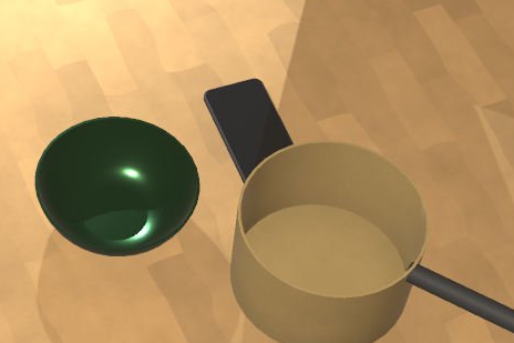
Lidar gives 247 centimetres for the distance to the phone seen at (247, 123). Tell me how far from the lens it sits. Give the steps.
Distance from the camera ≈ 247.0 cm (from the question)
Answer: 247.0 cm
